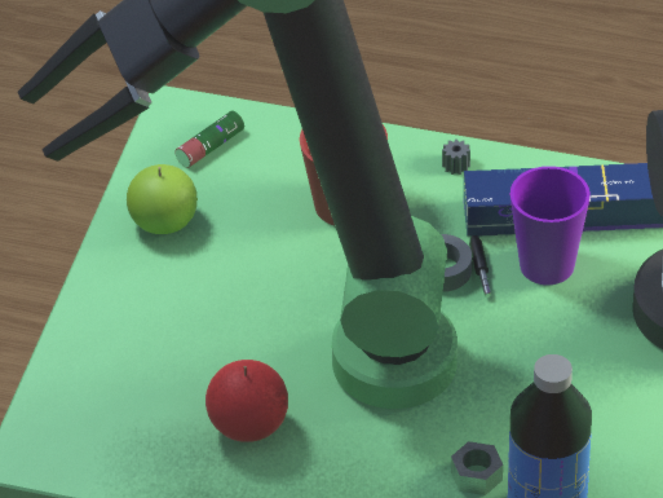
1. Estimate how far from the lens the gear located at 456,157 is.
around 295 centimetres
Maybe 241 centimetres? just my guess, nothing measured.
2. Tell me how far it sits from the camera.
around 295 centimetres
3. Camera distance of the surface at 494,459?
around 269 centimetres
